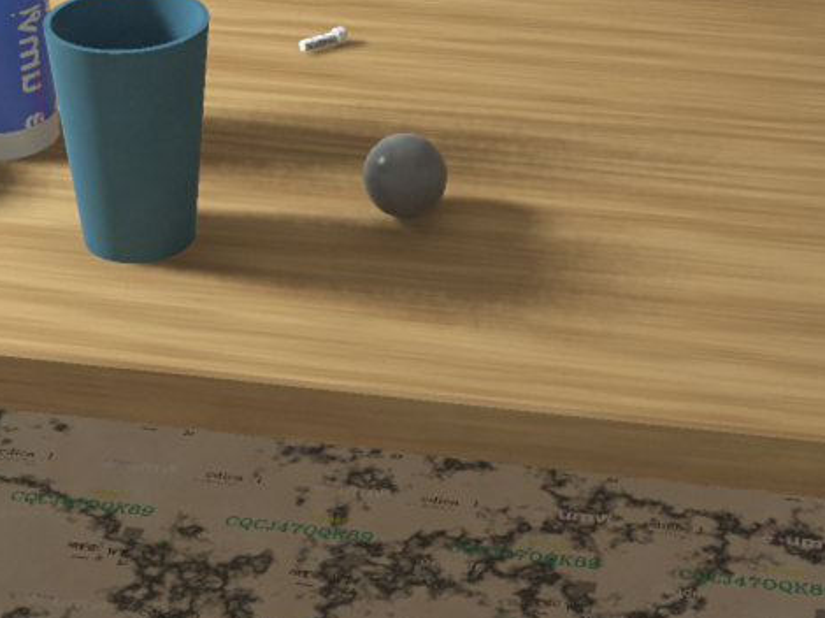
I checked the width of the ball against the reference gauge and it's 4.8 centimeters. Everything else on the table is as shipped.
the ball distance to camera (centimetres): 130.3
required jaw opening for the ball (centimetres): 4.8
